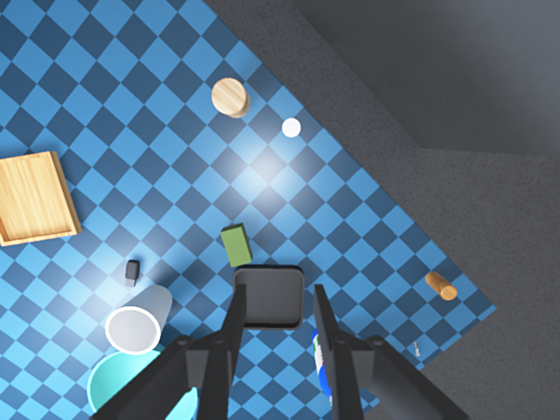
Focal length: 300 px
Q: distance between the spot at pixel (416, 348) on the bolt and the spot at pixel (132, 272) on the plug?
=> Around 444mm.
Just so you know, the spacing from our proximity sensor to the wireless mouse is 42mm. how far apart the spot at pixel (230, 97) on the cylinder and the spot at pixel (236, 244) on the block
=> Close to 187mm.
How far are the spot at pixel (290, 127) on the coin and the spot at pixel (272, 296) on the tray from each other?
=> Just about 244mm.
